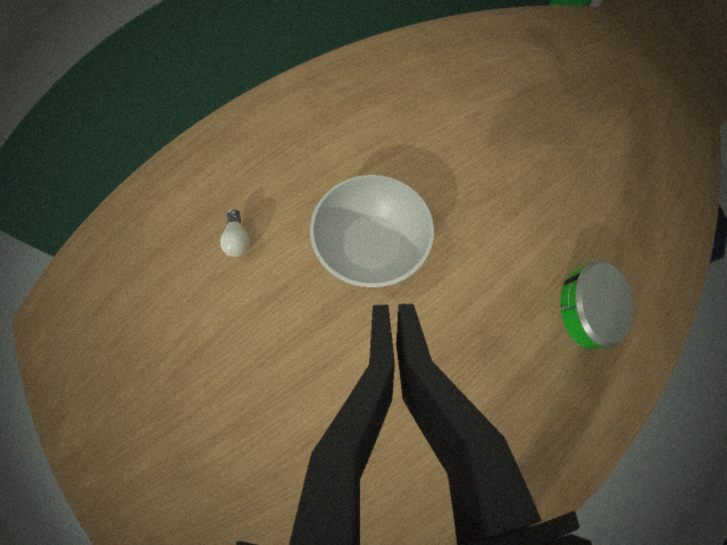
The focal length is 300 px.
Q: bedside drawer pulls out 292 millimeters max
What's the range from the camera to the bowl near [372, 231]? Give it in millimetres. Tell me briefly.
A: 266 millimeters from the camera.
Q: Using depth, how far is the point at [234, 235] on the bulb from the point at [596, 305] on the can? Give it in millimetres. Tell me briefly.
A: Looks like 332 millimeters.
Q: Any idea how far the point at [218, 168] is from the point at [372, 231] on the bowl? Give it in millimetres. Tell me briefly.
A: ~192 millimeters
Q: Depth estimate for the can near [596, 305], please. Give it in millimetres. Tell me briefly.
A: 211 millimeters from the camera.
